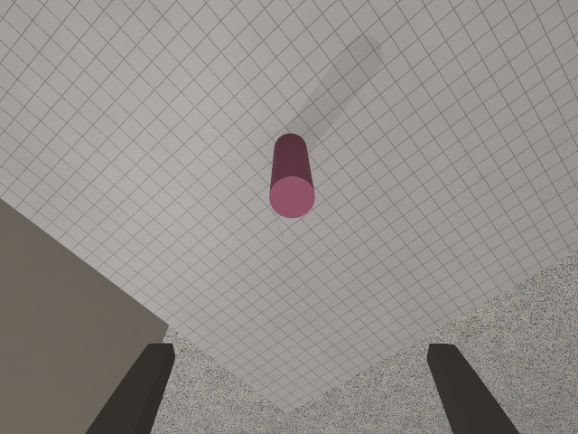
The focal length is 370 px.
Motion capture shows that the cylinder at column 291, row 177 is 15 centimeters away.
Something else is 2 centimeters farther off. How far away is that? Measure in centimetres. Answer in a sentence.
Going by the figure you gave, it's 17 centimeters.
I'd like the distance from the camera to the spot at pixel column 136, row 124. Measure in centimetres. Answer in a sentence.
The spot at pixel column 136, row 124 has a depth from the camera of 20.8 centimeters.
